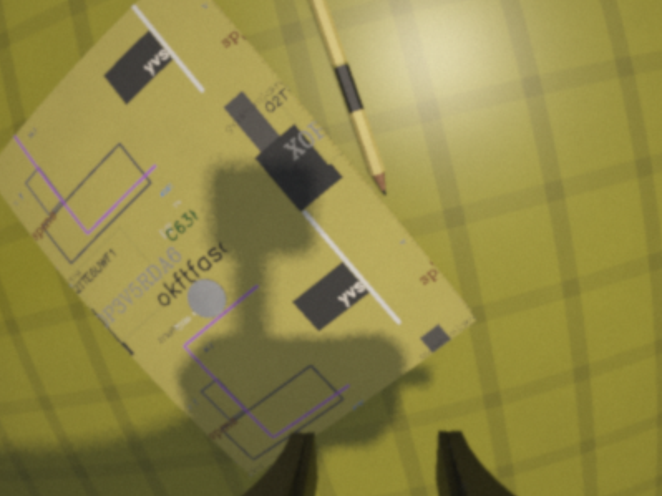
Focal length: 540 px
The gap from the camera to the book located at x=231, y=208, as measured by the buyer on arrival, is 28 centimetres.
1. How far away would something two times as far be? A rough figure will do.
56 centimetres
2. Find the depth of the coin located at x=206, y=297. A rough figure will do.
About 29 centimetres
